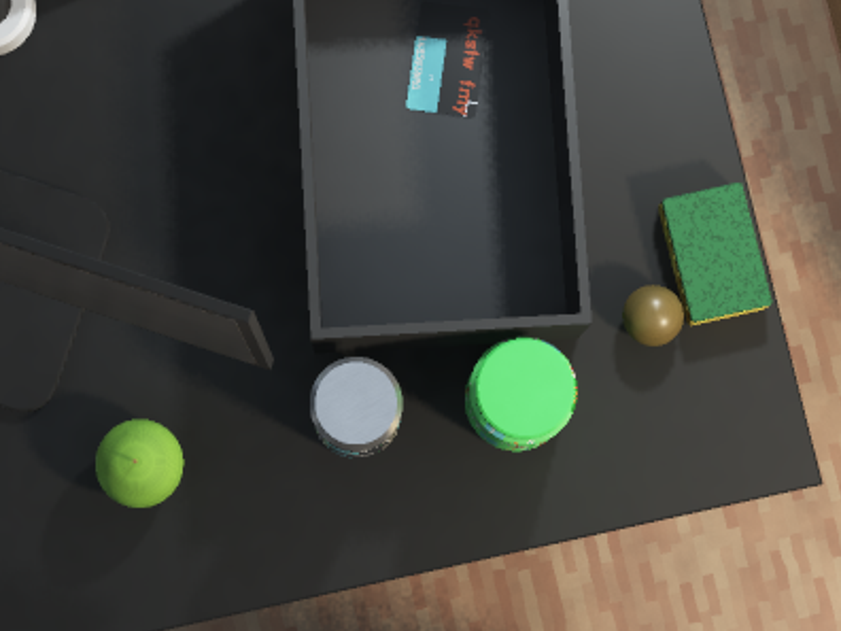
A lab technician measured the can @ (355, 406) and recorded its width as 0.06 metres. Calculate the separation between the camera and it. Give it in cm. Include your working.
Real size = 6.0 cm (your figure)
Edges: (311, 407), (402, 407)
Size in the image = 402 - 311 = 91 px
Focal length ≈ 2470 px
Depth = focal length × real size / size in the image = 2470 × 6.0 / 91 = 162.9 cm
